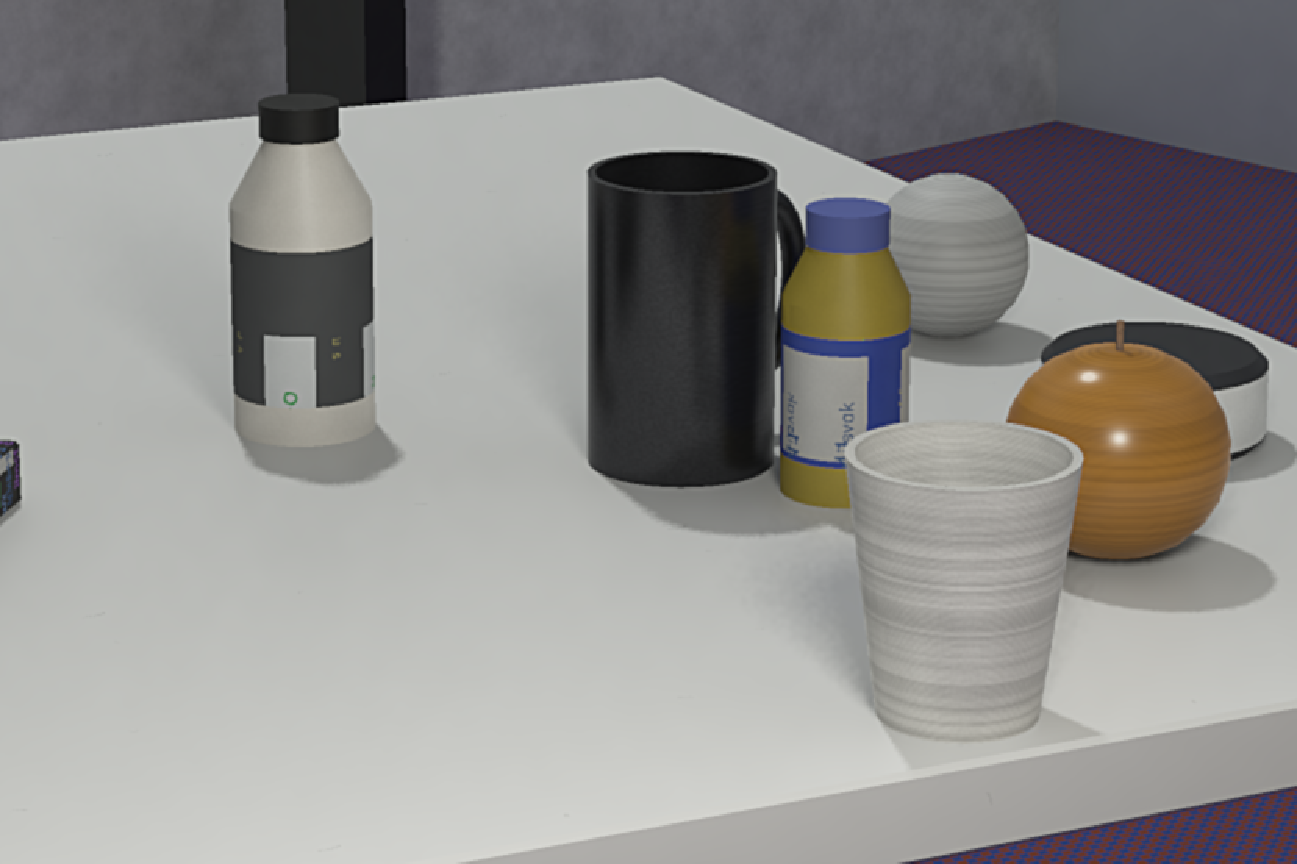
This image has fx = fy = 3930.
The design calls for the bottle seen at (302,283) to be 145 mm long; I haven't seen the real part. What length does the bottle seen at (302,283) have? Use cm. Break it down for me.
Distance ≈ 146.3 cm
Edge pixels: (298, 94), (305, 445)
Size in the image = √((305 - 298)² + (445 - 94)²) = 351 px
Physical size = distance × size in the image / focal length = 146.3 × 351 / 3930 = 13.1 cm
